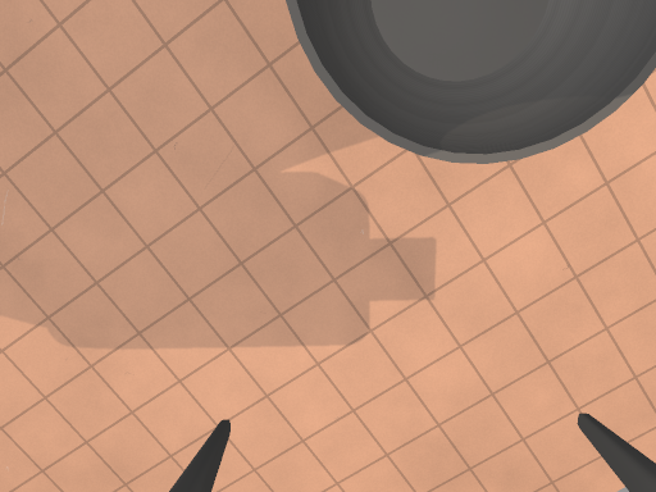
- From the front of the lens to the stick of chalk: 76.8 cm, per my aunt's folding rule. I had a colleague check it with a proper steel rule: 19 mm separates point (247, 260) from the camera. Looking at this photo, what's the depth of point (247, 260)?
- I think there's been a mix-up: it looks like 18.7 cm, not 19 mm.
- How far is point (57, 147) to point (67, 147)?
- About 0.4 cm.
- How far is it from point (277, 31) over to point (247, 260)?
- About 8.9 cm.
